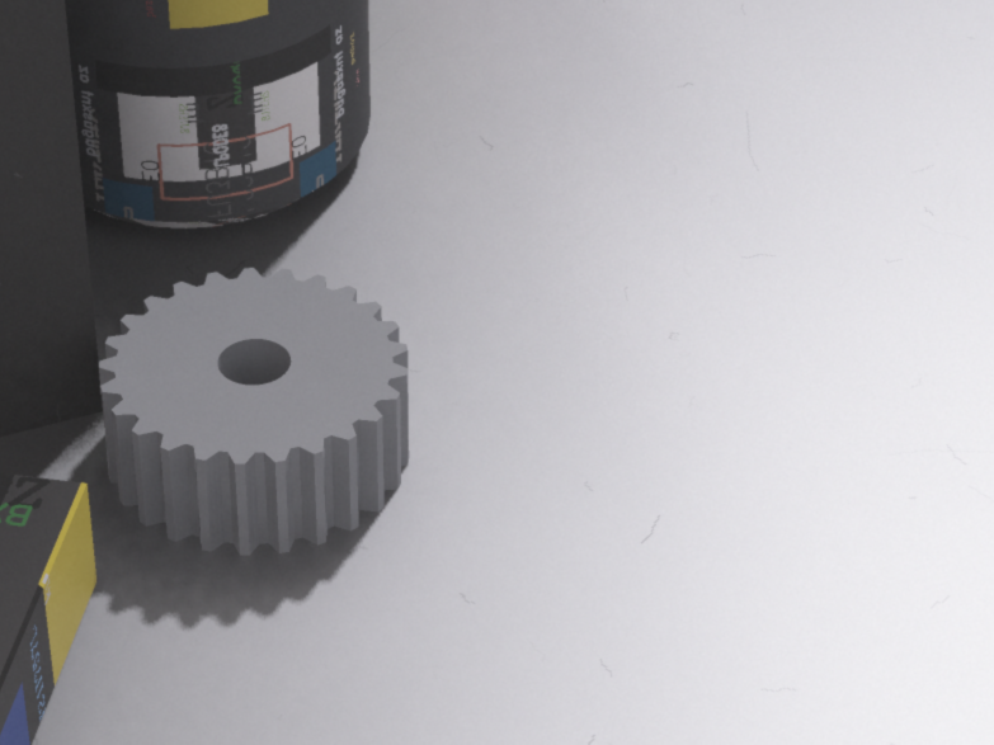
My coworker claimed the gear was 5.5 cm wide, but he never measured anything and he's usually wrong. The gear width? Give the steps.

Depth ≈ 57.5 cm
Edge pixels: (103, 411), (408, 411)
Size in the image = 408 − 103 = 305 px
Focal length ≈ 2980 px
True size = depth × size in the image / focal length = 57.5 × 305 / 2980 = 5.9 cm
